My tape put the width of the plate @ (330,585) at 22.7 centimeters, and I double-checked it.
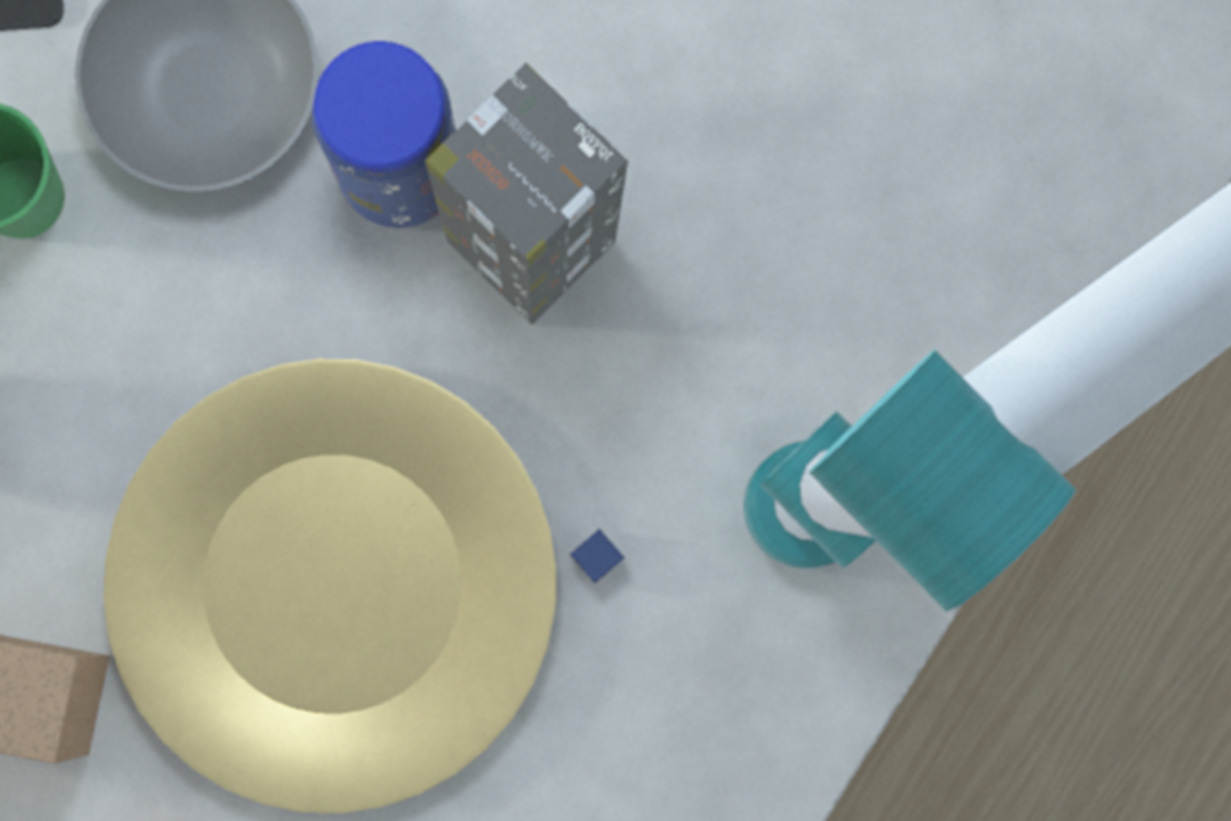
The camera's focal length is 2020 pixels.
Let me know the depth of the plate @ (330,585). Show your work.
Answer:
True size: about 22.7 cm (as stated)
Opposite edges: (104, 586), (555, 586)
Size in the image = 555 - 104 = 451 px
Depth = focal length * true size / size in the image = 2020 * 22.7 / 451 = 101.7 cm
